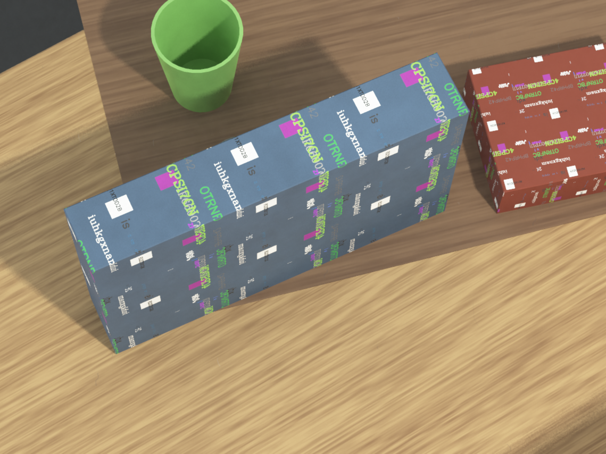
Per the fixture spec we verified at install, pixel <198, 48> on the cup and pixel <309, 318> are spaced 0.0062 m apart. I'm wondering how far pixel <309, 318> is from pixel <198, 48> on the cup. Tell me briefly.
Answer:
0.0062 m can't be right. It looks like about 0.26 m.
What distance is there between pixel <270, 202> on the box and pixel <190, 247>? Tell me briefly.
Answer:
Estimated: 0.07 m.
